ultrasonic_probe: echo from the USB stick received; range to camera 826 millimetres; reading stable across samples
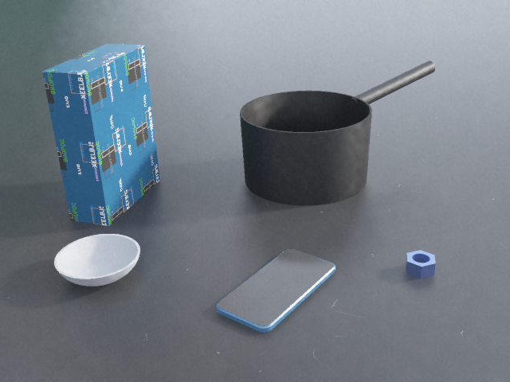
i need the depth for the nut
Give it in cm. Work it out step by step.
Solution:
True size ≈ 3.2 cm
Endpoints: (406, 263), (434, 265)
Size in the image = √((434 - 406)² + (265 - 263)²) = 28 px
Focal length ≈ 620 px
Depth = focal length × true size / size in the image = 620 × 3.2 / 28 = 70.9 cm
